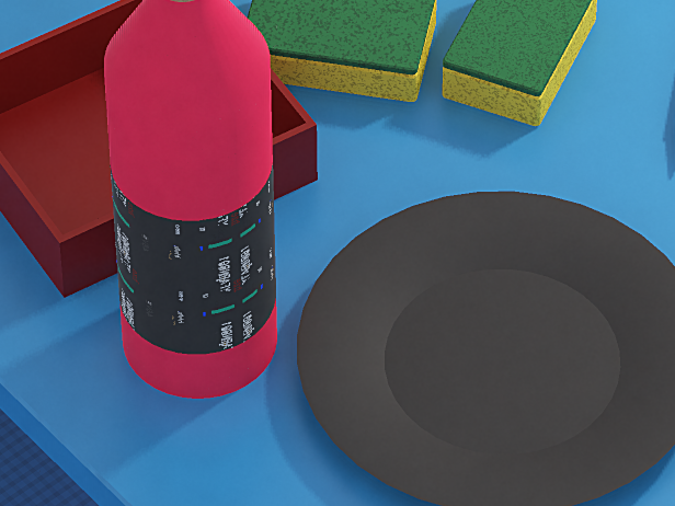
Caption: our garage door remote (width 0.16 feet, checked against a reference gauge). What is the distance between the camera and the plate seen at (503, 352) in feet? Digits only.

8.2

